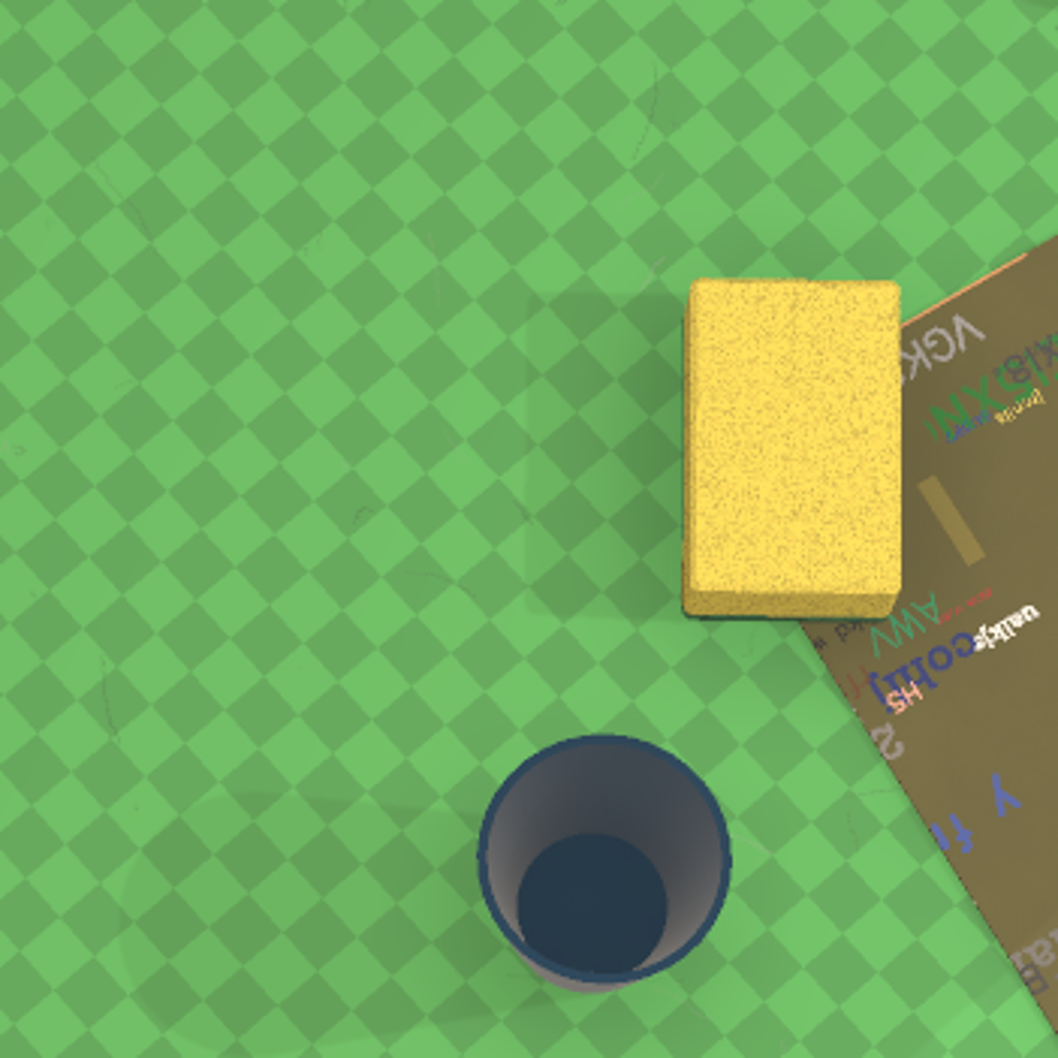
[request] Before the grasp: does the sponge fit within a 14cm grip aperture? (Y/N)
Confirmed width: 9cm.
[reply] Y
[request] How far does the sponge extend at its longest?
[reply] roughly 14cm
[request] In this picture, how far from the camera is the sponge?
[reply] roughly 227cm
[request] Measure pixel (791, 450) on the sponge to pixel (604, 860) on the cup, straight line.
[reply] roughly 19cm
